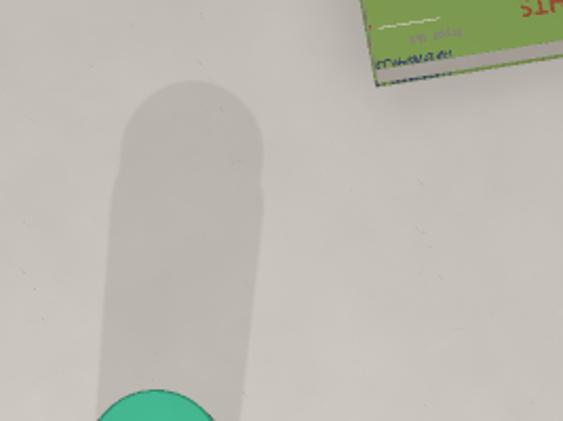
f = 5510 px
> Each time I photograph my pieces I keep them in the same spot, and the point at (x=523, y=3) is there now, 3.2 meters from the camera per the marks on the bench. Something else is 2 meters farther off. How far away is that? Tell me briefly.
Going by the figure you gave, it's 5.2 meters.
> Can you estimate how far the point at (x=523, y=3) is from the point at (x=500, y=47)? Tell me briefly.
0.03 meters
